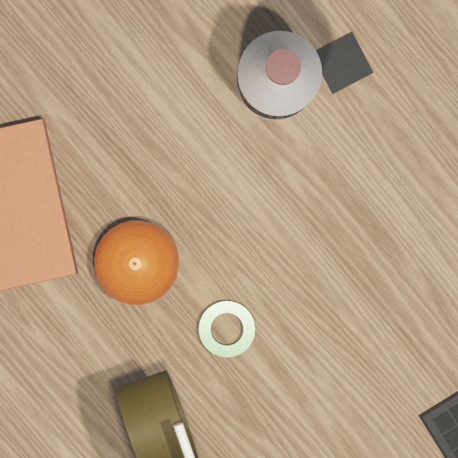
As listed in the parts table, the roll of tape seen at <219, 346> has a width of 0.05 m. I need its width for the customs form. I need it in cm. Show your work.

Actual size = 5.0 cm (your figure)
Answer: 5.0 cm
